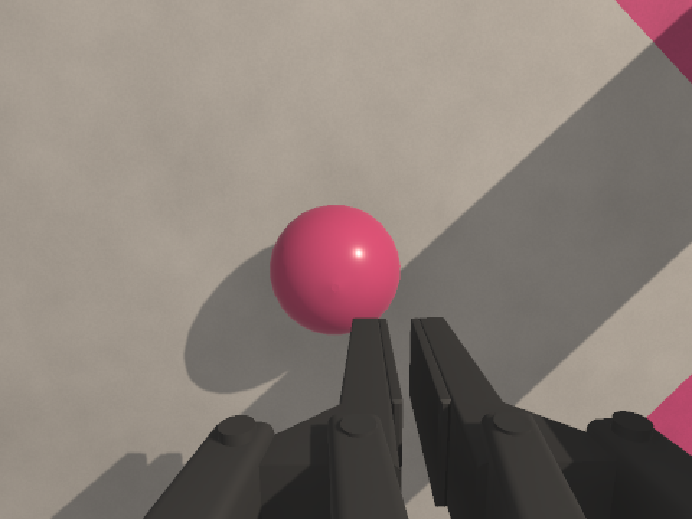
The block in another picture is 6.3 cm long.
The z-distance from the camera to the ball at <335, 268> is 13.3 cm.
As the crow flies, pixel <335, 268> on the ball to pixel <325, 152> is 5.3 cm.
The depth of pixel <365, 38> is 15.9 cm.
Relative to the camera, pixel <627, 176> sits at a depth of 17.1 cm.
